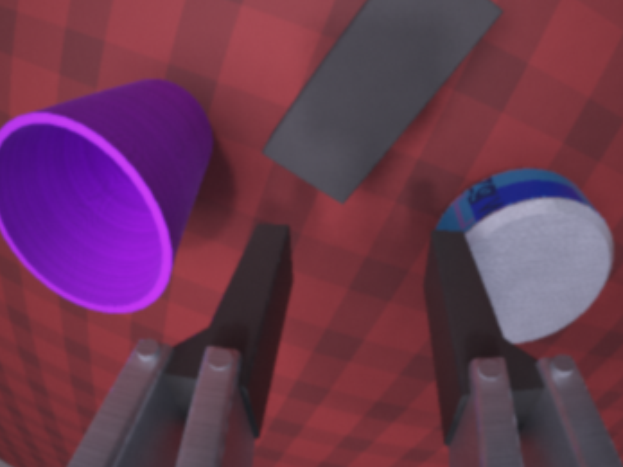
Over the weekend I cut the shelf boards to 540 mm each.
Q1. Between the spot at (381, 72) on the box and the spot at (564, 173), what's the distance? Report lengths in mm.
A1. Approx. 104 millimeters.

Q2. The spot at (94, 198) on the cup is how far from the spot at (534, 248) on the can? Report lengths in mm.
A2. Approx. 190 millimeters.

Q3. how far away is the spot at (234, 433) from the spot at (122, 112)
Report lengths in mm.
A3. Approx. 104 millimeters.

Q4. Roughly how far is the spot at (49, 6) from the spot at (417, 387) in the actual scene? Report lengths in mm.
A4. Approx. 307 millimeters.

